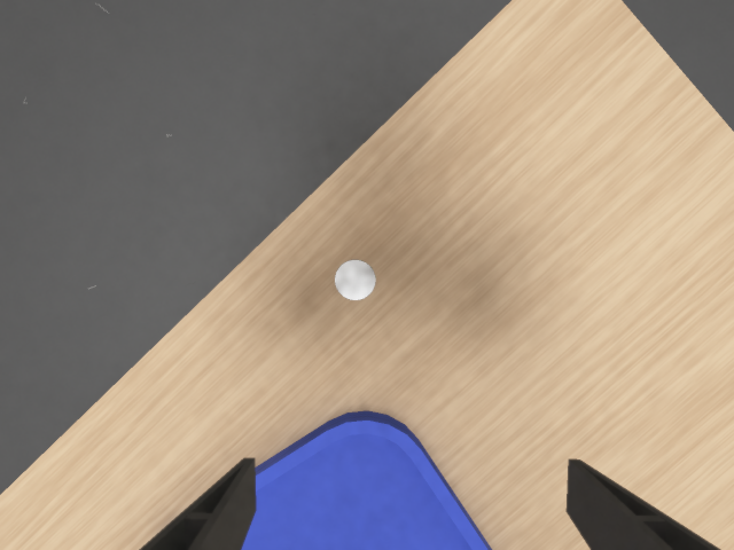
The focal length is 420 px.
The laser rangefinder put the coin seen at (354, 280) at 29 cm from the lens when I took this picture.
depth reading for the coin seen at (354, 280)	29 cm.
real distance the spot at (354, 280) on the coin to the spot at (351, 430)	10 cm.
